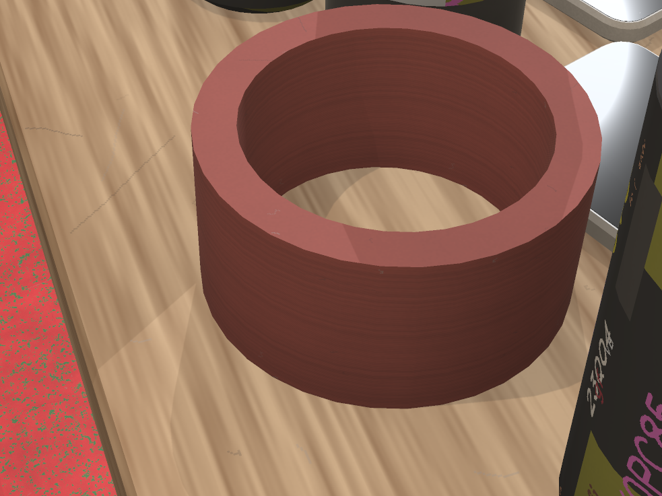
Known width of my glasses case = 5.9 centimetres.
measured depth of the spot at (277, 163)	35.6 centimetres.
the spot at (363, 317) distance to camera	29.3 centimetres.
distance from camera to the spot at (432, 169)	37.2 centimetres.
